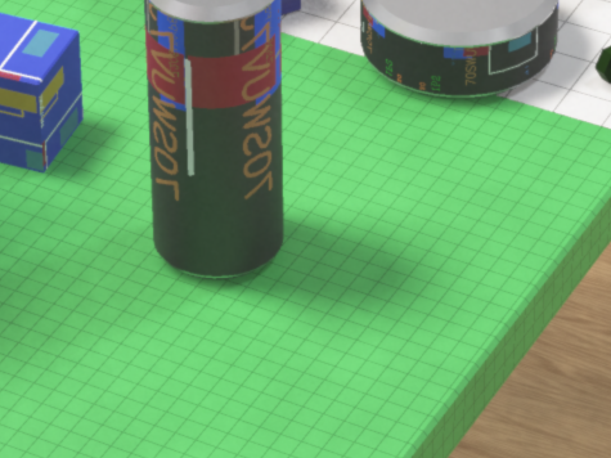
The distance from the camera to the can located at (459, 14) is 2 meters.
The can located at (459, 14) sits 2 meters from the camera.
